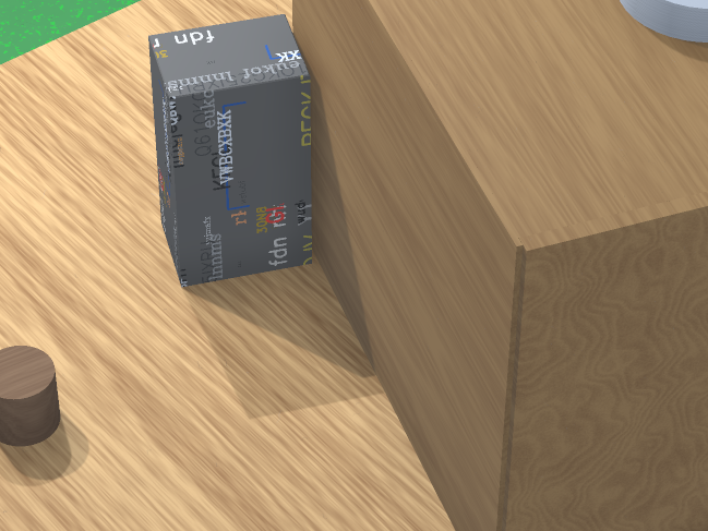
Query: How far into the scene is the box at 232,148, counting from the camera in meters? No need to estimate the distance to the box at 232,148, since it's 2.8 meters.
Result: 2.8 meters
